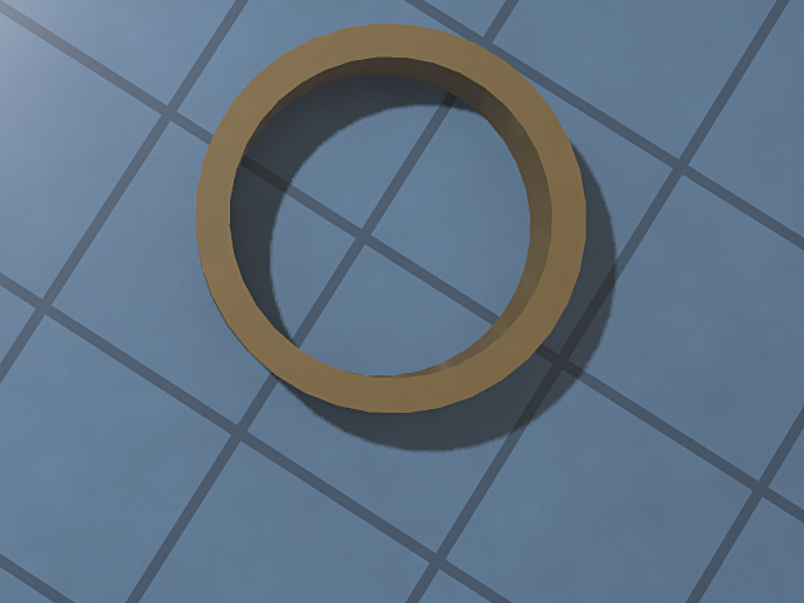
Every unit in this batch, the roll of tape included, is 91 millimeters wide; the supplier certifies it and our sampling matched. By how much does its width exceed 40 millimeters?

51 millimeters

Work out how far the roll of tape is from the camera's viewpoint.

about 359 millimeters

